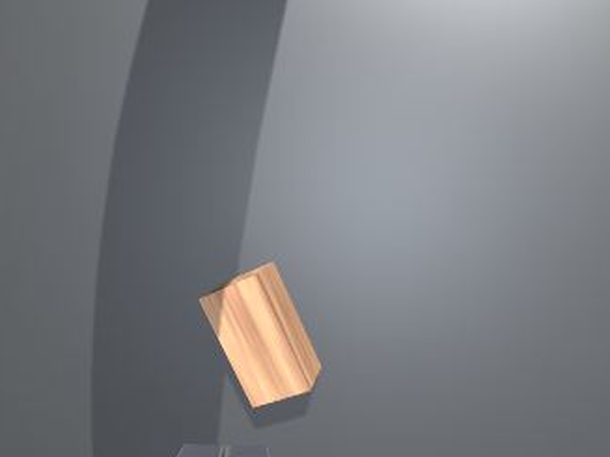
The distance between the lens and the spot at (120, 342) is 27cm.
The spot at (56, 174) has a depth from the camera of 26cm.
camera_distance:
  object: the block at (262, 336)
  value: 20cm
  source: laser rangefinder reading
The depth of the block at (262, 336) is 20cm.
